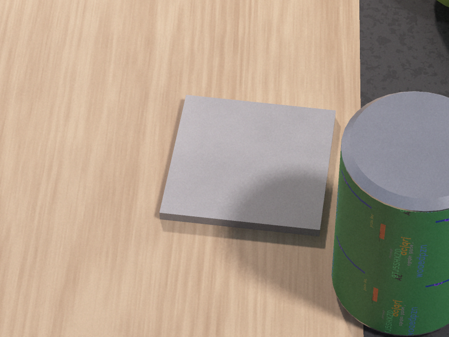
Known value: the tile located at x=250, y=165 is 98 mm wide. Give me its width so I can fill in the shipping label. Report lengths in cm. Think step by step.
True size ≈ 9.8 cm (from the question)
There's nothing to calculate: the width is 9.8 cm.
